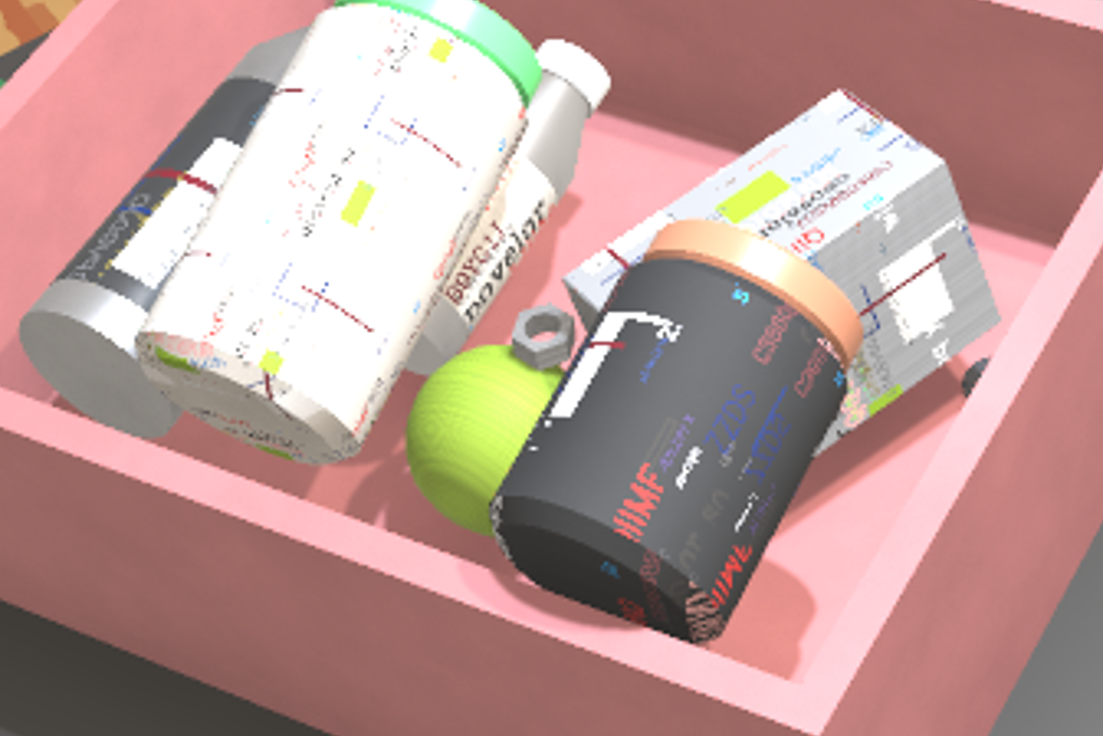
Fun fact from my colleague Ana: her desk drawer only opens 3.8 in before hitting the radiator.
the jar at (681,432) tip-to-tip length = 4.7 in
